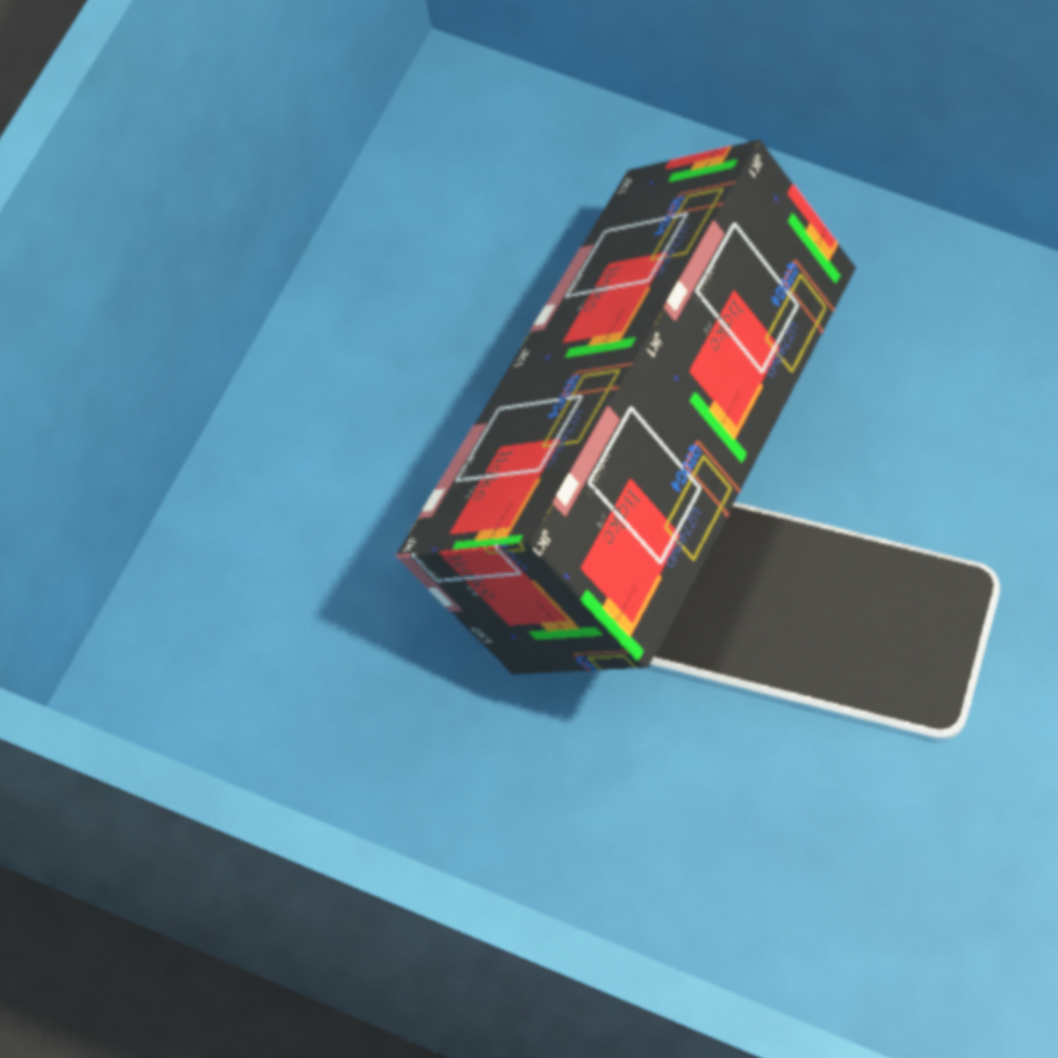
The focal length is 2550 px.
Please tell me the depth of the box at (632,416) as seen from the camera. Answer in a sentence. It's roughly 875 millimeters from the lens.
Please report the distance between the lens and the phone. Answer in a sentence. It's 951 millimeters away.
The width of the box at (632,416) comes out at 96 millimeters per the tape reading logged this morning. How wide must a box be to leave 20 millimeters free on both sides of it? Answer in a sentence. That would be 136 millimeters.
